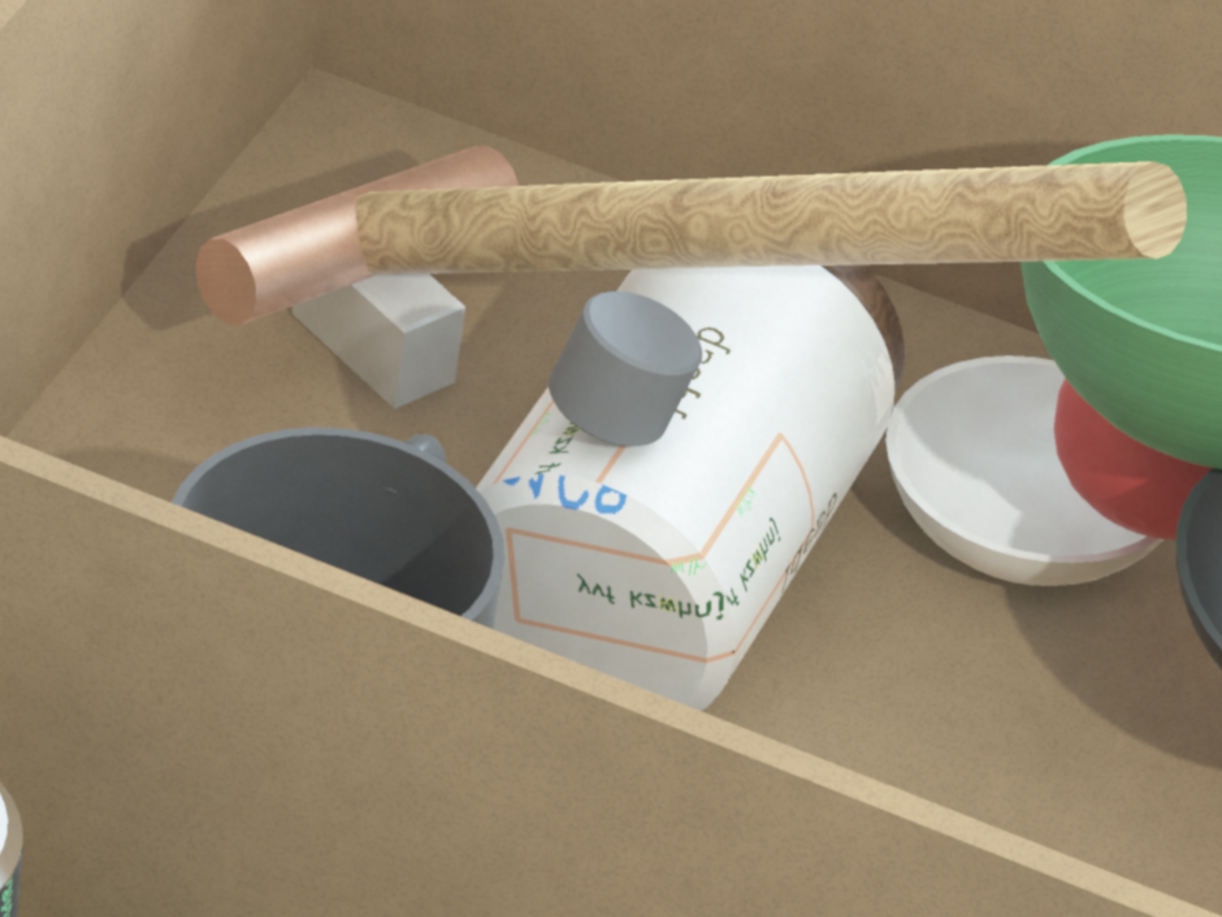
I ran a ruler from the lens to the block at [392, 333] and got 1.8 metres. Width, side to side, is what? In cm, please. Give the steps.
Distance from the camera = 180.0 cm, as given
Edges: (351, 285), (455, 381)
Size in pixels = √((455 − 351)² + (381 − 285)²) = 142 px
Focal length ≈ 5410 px
True size = distance from the camera × size in pixels ÷ focal length = 180.0 × 142 ÷ 5410 = 4.7 cm
